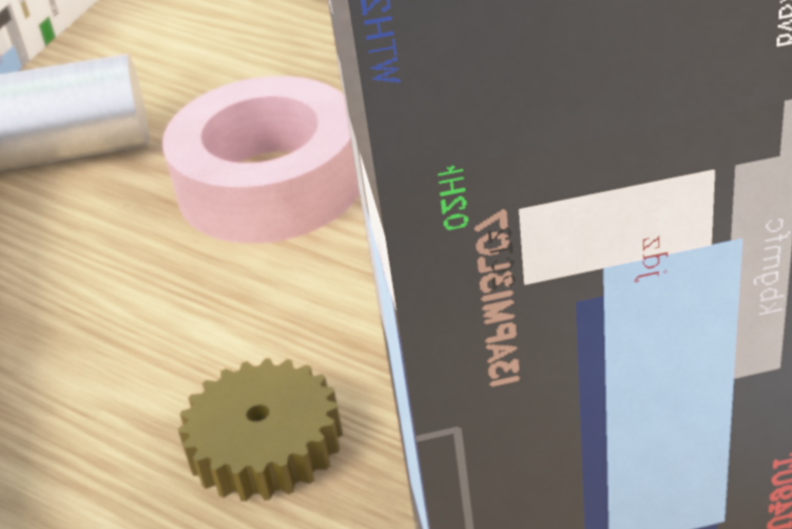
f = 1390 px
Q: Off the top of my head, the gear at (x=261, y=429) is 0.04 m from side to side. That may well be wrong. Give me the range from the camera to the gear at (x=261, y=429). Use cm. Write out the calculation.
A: Physical size ≈ 3.5 cm
Endpoints: (184, 450), (338, 408)
Size in pixels = √((338 - 184)² + (450 - 408)²) = 160 px
Depth = focal length × physical size / size in pixels = 1390 × 3.5 / 160 = 30.4 cm
